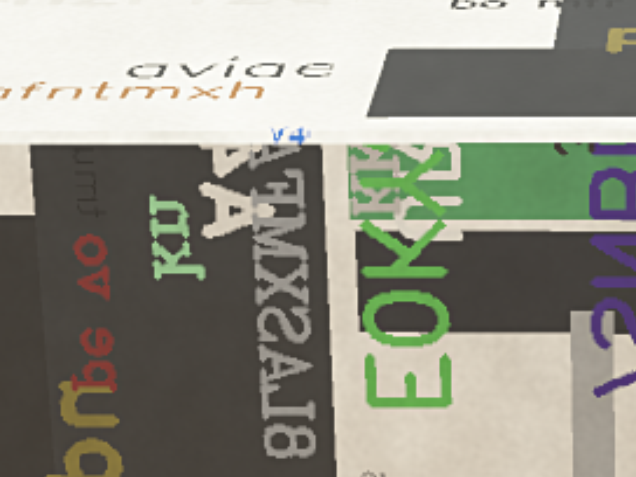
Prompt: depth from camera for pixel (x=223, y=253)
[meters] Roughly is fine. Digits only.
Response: 0.26

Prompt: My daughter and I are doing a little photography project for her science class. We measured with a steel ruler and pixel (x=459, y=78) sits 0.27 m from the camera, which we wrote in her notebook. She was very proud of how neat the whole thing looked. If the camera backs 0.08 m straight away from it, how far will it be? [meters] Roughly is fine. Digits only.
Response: 0.35

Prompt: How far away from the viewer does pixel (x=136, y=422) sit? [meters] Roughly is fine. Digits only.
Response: 0.27

